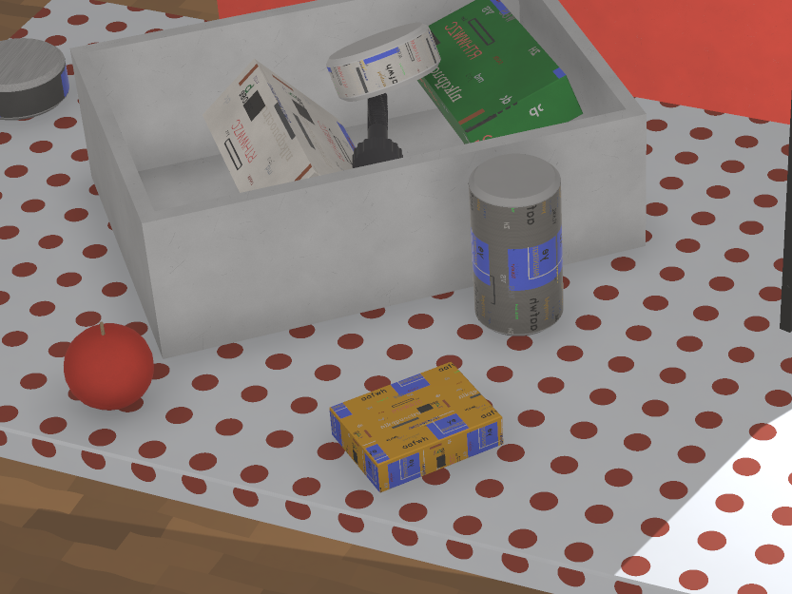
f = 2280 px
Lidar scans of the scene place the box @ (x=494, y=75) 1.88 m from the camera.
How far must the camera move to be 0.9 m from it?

0.98 m.

